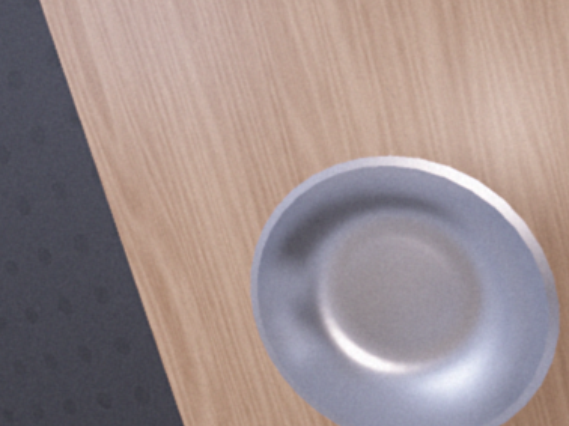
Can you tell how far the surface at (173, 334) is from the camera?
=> 10 in.
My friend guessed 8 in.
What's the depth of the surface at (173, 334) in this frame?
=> 10 in.
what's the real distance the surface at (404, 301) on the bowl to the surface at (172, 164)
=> 5 in.
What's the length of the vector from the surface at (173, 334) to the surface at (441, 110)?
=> 6 in.
